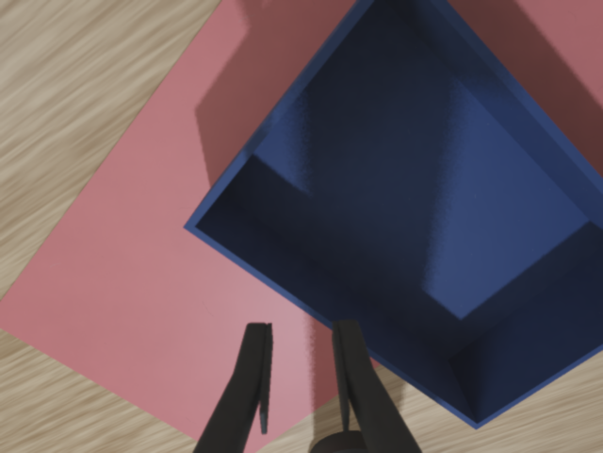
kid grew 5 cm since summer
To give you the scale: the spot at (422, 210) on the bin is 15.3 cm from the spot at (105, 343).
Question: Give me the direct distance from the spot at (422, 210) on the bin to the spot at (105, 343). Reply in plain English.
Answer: I get 15.3 cm.

